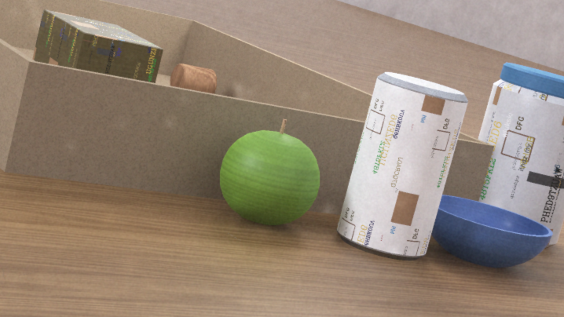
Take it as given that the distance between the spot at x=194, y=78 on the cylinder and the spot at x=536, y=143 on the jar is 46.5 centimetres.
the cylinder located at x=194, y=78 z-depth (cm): 135.4
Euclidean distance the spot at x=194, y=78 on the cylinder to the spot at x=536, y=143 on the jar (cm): 46.5
